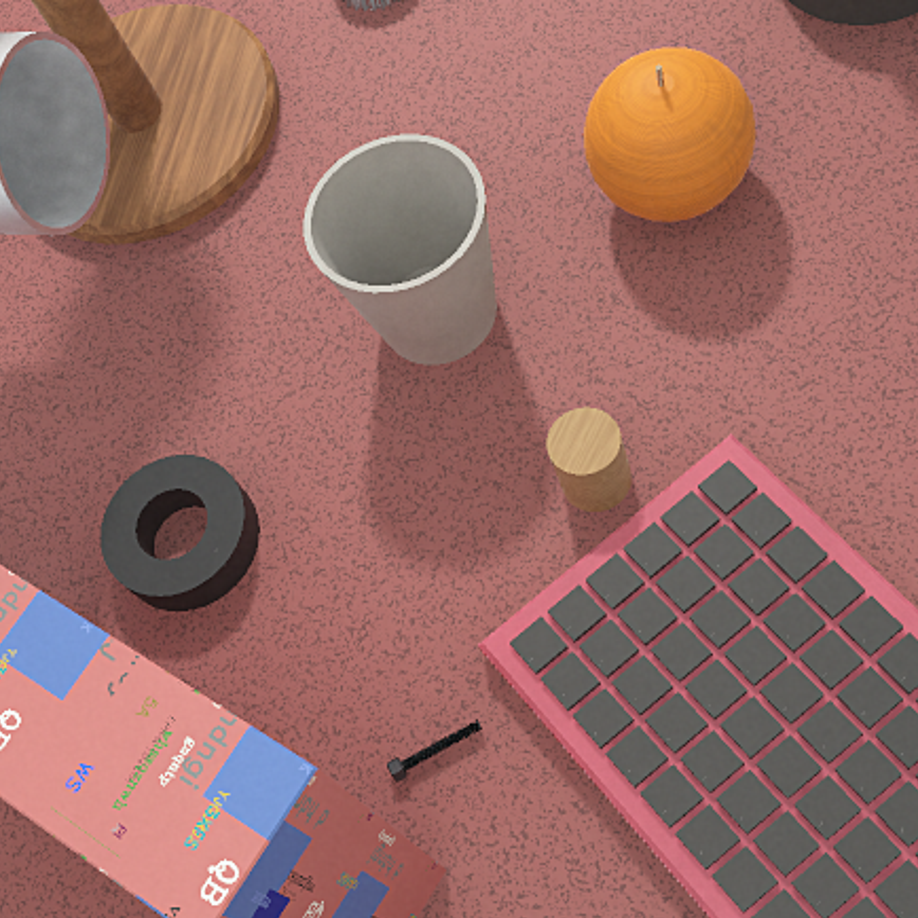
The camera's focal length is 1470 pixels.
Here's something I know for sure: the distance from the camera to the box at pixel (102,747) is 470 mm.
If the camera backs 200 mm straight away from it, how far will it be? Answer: 670 mm
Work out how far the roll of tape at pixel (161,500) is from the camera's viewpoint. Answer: about 692 mm
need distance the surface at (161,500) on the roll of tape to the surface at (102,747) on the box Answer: about 237 mm
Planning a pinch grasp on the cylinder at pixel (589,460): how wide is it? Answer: about 30 mm
